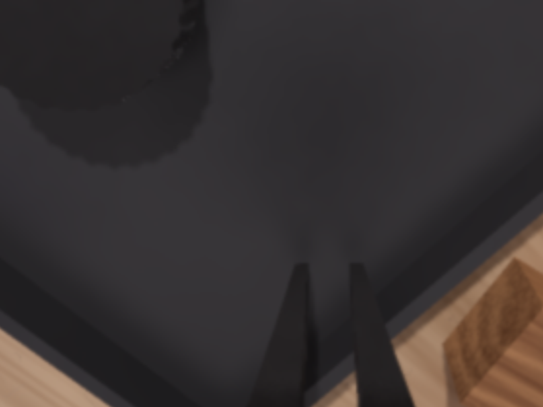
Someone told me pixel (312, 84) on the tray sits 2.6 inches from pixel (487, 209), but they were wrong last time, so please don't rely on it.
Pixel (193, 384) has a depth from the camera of 7.5 inches.
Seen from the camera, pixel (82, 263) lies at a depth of 7 inches.
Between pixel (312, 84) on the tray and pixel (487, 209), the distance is 2.2 inches.
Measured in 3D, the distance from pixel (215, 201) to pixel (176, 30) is 2.1 inches.
